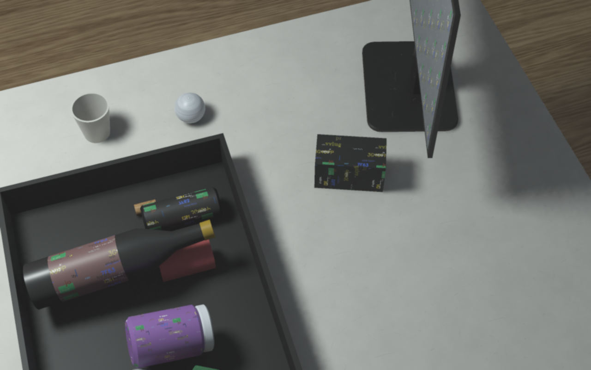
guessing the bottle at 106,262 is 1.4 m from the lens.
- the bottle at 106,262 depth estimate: 1.49 m
